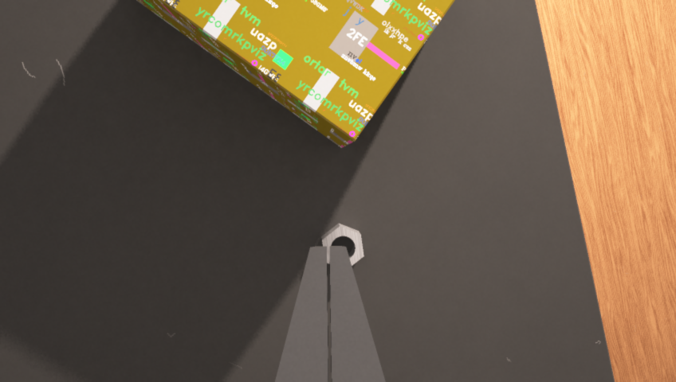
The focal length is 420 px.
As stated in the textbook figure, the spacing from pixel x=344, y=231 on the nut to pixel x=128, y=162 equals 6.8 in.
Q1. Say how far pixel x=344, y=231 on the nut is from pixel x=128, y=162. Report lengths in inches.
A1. 6.8

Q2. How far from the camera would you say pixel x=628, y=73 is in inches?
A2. 54.8

